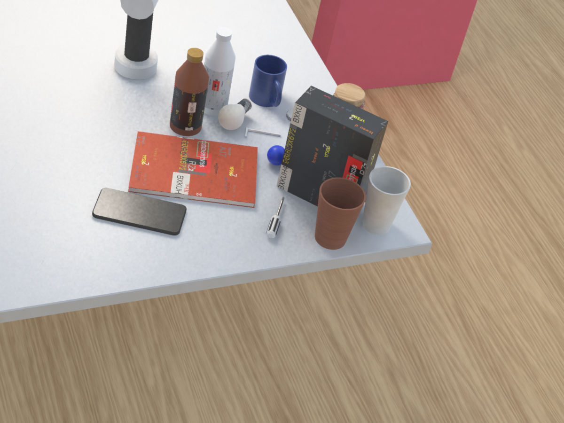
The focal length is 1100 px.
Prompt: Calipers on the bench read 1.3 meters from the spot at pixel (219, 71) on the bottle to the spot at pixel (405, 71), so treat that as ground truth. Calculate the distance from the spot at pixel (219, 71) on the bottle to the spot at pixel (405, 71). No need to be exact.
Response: 1.3 meters.

